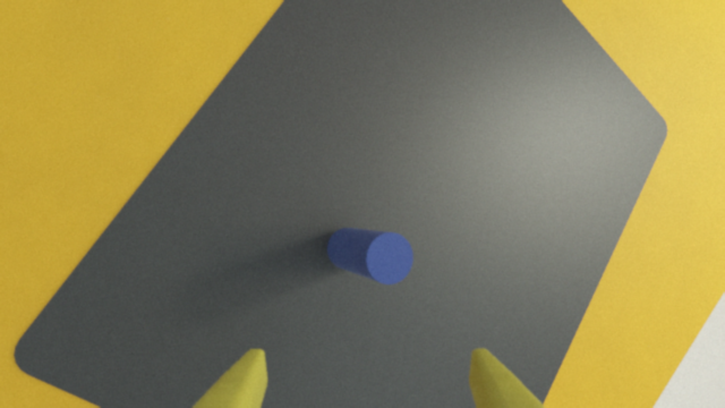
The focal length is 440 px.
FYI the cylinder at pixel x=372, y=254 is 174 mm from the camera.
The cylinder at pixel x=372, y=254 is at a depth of 174 mm.
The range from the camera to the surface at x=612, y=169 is 296 mm.
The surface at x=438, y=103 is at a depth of 244 mm.
